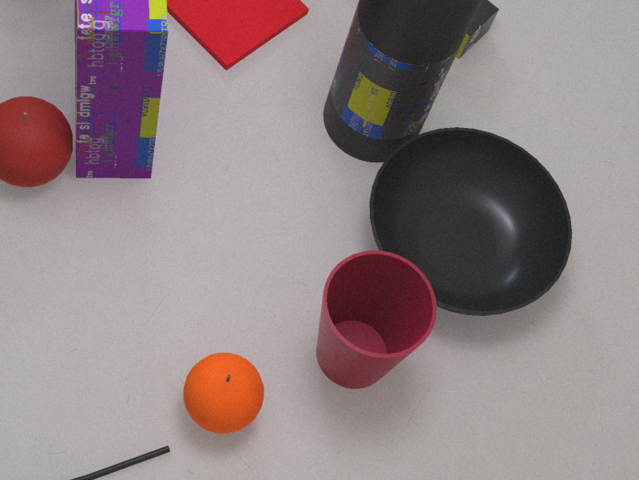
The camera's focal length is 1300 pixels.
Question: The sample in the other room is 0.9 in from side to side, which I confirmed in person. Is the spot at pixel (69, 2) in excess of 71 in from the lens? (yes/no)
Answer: no

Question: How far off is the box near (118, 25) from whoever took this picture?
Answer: 35.5 in

